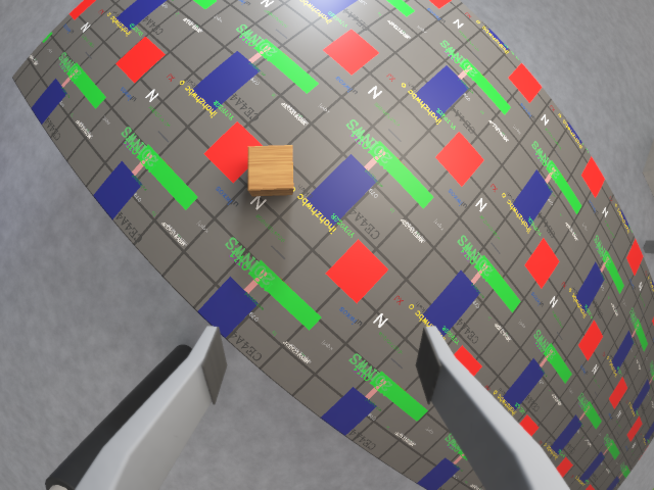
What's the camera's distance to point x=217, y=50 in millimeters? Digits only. 371
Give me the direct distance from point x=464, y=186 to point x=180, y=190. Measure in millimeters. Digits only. 356
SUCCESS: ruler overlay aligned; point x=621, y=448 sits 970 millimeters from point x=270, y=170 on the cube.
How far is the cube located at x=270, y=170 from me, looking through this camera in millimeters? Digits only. 335
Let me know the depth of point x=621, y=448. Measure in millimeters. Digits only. 482
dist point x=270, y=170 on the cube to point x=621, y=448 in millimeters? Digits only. 970
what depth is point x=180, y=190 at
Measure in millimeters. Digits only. 369
